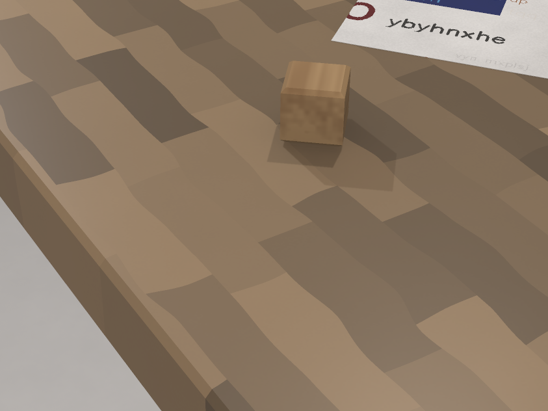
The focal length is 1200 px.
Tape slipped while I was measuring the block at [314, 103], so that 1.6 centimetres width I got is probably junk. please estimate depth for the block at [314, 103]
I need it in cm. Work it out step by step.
Real size ≈ 2.1 cm
Endpoints: (280, 100), (348, 106)
Size in the image = √((348 − 280)² + (106 − 100)²) = 68 px
Depth = focal length × real size ÷ size in the image = 1200 × 2.1 ÷ 68 = 37.1 cm
